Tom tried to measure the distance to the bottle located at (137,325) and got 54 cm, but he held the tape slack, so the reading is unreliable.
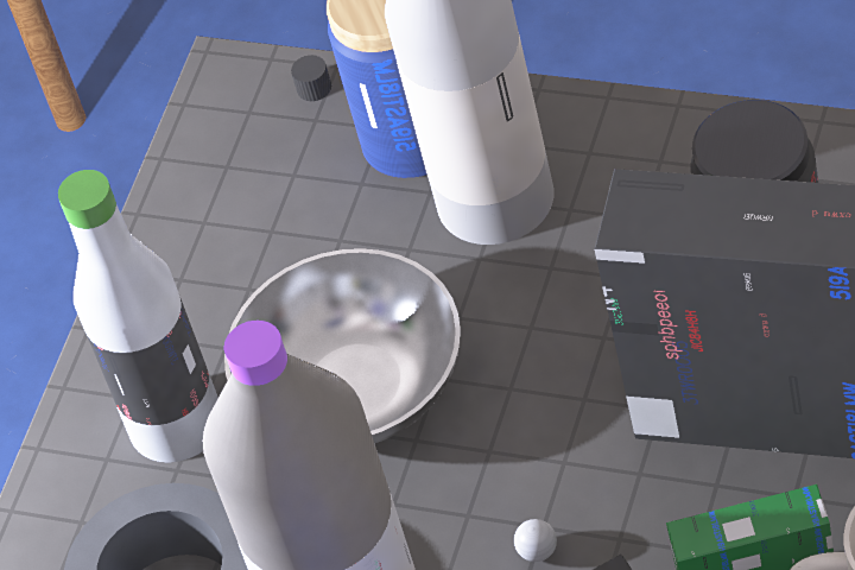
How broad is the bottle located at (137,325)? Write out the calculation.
Depth ≈ 200.7 cm
Edge pixels: (87, 333), (179, 295)
Apparent size = √((179 - 87)² + (333 - 295)²) = 100 px
Focal length ≈ 3400 px
True size = depth × apparent size / focal length = 200.7 × 100 / 3400 = 5.9 cm
